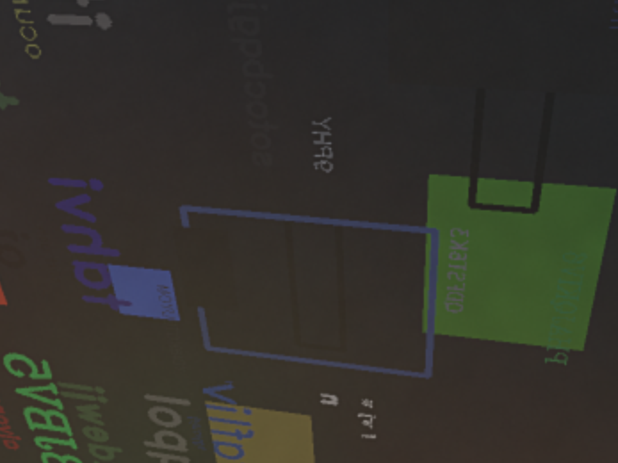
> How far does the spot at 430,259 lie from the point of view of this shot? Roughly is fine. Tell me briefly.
Close to 17 centimetres.
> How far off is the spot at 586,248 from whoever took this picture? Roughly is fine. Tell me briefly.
16 centimetres from the camera.
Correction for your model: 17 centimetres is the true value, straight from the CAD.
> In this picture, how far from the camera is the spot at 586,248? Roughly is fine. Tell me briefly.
Depth: 17 centimetres.
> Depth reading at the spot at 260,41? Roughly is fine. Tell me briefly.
16 centimetres.
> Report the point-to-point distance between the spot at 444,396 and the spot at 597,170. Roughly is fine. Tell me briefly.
6 centimetres
